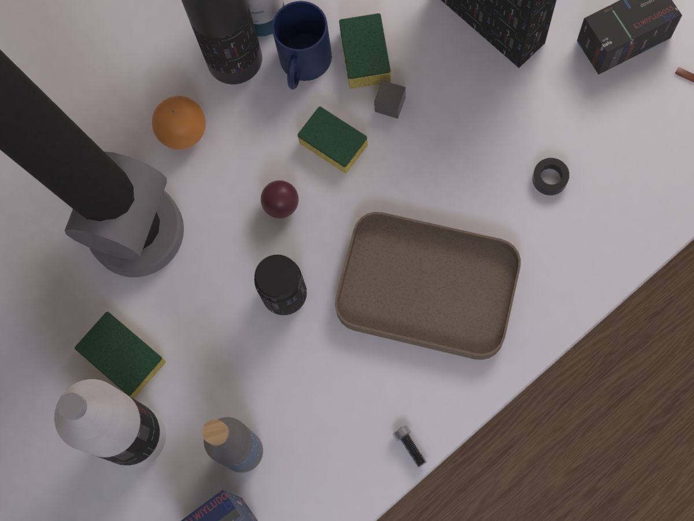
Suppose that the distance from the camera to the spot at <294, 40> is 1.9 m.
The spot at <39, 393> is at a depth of 1.8 m.
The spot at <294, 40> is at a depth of 1.9 m.
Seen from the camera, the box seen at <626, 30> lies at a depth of 1.8 m.
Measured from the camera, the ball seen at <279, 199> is 1.8 m away.
